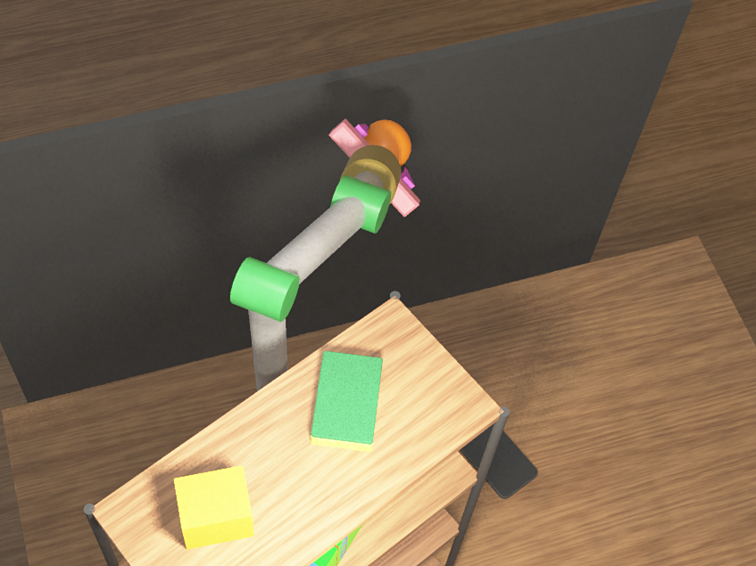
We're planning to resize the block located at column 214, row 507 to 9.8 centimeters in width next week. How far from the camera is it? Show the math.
True span: about 6.6 cm
Edges: (180, 514), (248, 501)
Span in the image = sqrt((248 - 180)^2 + (514 - 501)^2) = 69 px
Focal length: about 1230 px
Depth = focal length * true span / span in the image = 1230 * 6.6 / 69 = 117.7 cm
